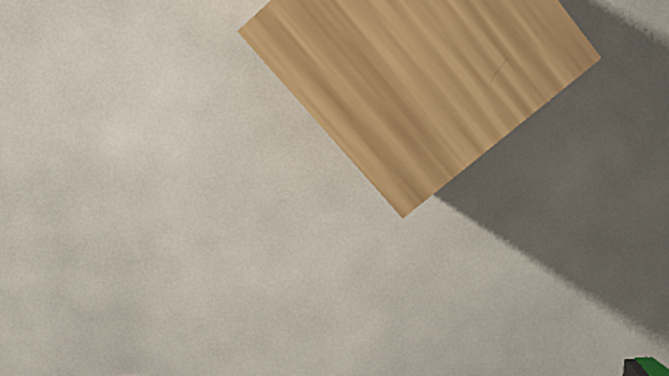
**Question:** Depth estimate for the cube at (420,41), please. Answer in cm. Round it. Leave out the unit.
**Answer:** 14

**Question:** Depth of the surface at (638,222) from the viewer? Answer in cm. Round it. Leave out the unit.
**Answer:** 22

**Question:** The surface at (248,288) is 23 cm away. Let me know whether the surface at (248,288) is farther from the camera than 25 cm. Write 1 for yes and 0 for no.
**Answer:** 0

